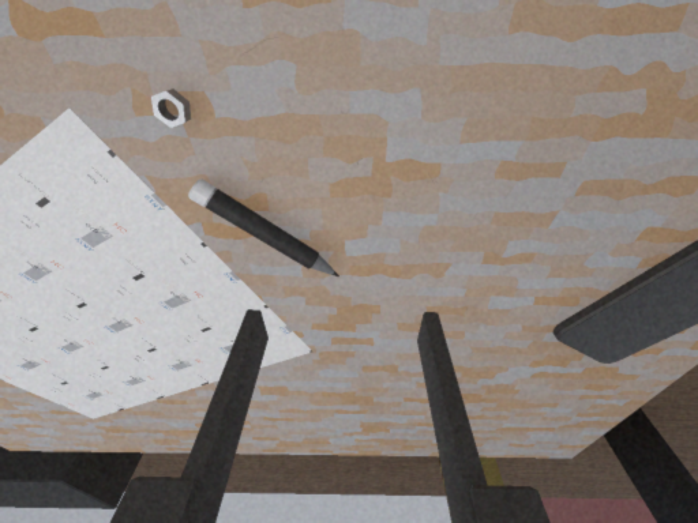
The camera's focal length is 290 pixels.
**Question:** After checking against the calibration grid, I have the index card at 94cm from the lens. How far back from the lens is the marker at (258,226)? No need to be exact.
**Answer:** 16cm

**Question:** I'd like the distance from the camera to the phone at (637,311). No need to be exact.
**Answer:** 20cm

